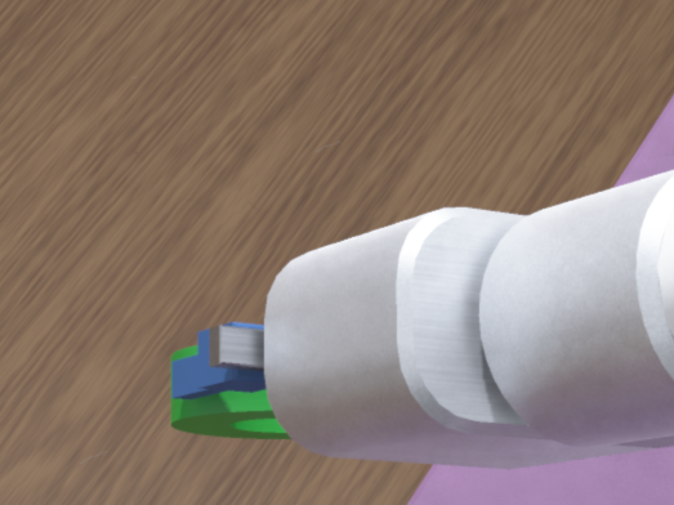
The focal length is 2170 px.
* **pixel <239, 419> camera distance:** 583 millimetres
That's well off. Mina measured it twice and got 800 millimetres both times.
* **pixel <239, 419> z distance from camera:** 800 millimetres
